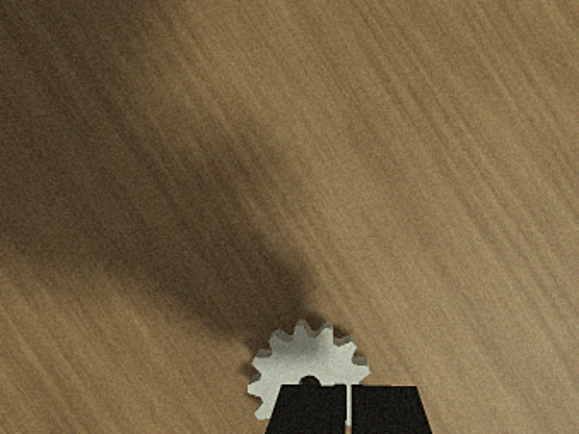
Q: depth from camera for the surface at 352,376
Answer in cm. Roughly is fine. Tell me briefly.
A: I'd estimate 15 cm.
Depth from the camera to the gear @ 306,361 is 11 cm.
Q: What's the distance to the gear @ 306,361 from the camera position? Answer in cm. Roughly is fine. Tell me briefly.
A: It's 11 cm, as stated.
